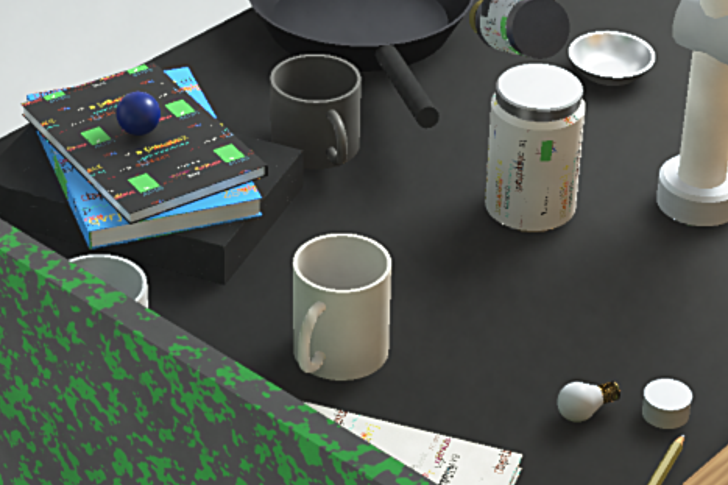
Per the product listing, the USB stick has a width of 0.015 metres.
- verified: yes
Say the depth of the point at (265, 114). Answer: about 2.23 metres
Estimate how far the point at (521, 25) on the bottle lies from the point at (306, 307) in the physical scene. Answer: about 0.35 metres
